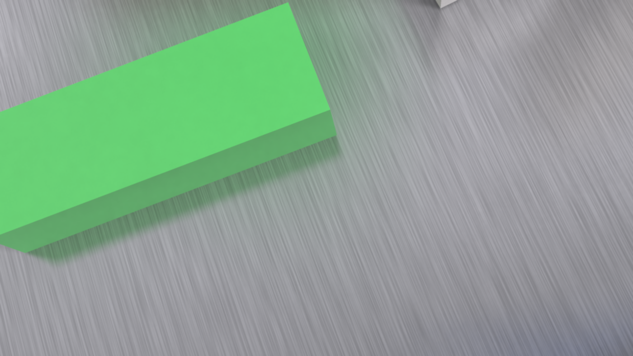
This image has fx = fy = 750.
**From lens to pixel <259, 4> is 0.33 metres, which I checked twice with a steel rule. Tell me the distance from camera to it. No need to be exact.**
0.33 metres

